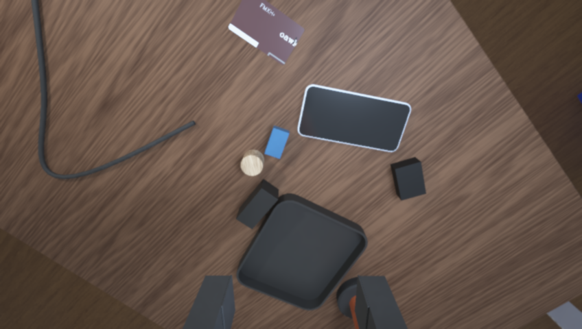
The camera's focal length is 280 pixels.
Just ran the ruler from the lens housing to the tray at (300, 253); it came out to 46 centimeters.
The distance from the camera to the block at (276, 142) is 38 centimeters.
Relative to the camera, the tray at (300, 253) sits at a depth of 46 centimeters.
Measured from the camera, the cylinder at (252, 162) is 38 centimeters away.
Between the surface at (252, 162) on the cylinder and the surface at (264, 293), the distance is 24 centimeters.
